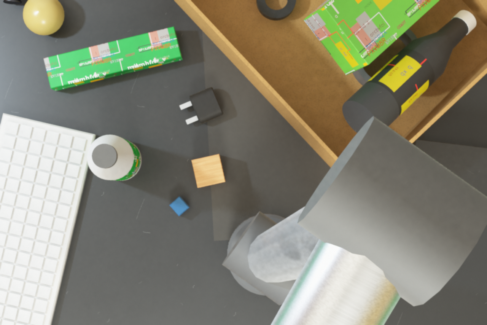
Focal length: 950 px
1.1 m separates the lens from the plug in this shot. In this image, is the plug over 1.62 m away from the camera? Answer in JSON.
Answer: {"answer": false}
